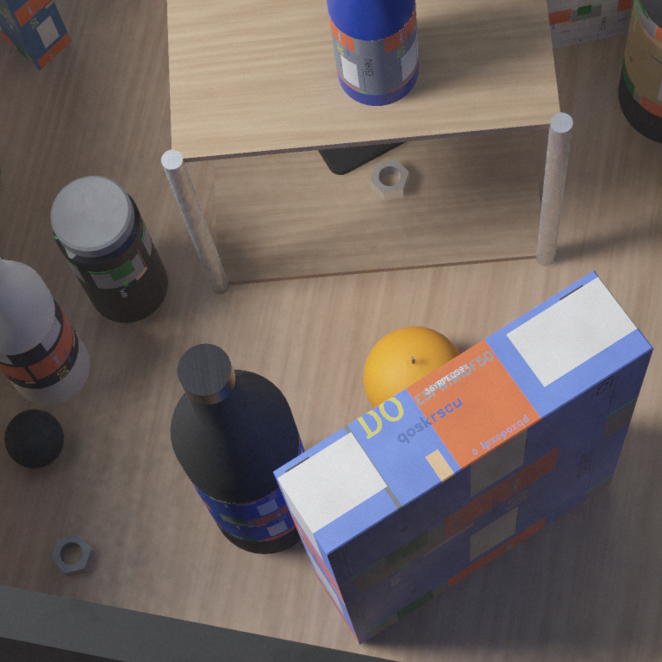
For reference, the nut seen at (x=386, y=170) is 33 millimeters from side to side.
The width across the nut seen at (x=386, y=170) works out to 33 millimeters.
